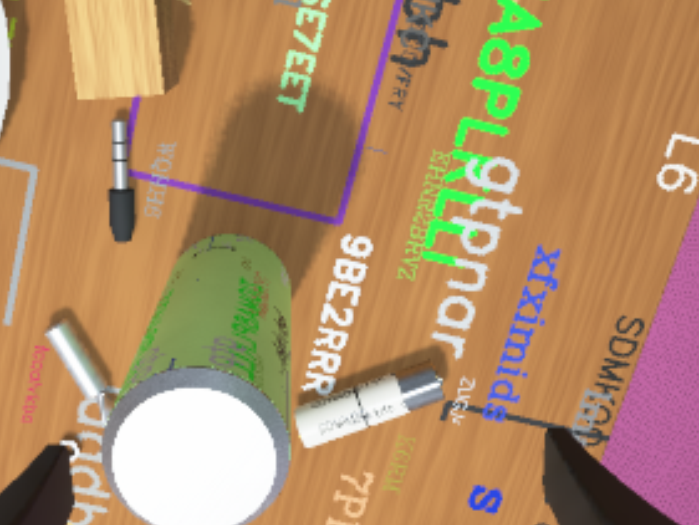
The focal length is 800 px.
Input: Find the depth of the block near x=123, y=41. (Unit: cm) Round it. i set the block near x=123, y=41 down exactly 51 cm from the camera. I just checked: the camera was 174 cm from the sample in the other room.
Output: 51
